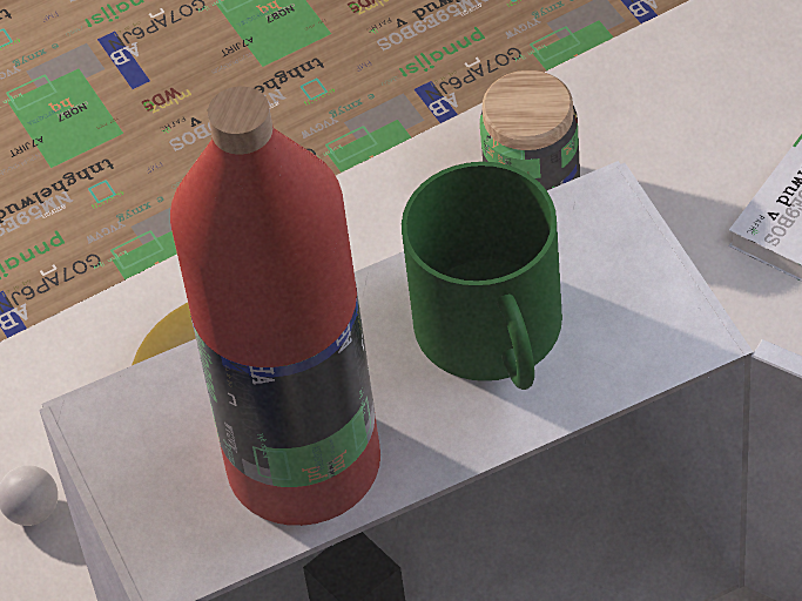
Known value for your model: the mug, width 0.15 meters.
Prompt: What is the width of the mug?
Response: The mug measures 0.15 meters across.

